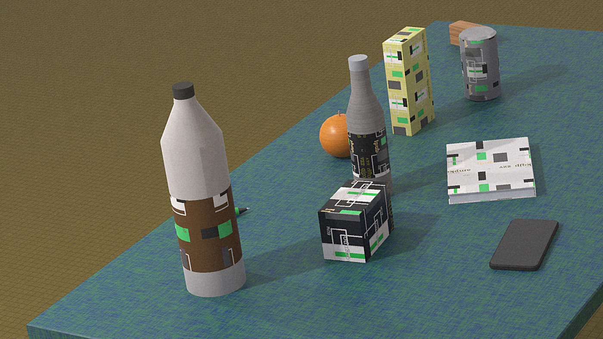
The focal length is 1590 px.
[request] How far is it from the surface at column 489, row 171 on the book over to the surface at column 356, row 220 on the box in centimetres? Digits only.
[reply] 32
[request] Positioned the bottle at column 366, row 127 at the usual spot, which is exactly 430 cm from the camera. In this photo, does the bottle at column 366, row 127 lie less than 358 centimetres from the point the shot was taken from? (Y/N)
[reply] N
